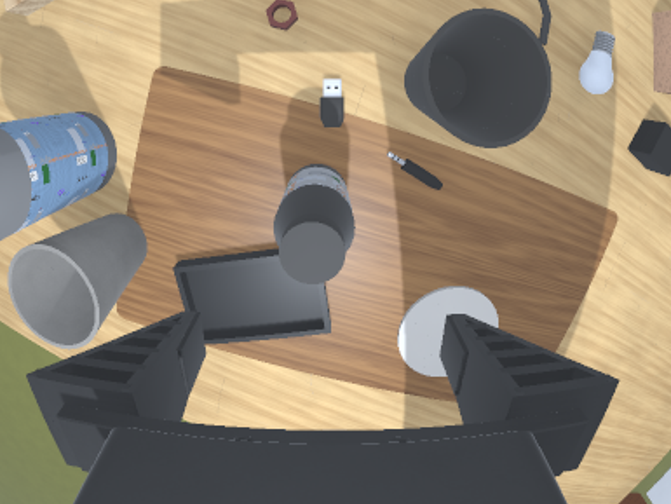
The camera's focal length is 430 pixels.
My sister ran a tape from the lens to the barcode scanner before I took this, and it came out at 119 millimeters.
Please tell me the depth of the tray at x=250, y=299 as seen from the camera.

approximately 328 millimeters

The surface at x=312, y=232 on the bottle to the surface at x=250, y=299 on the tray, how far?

approximately 159 millimeters

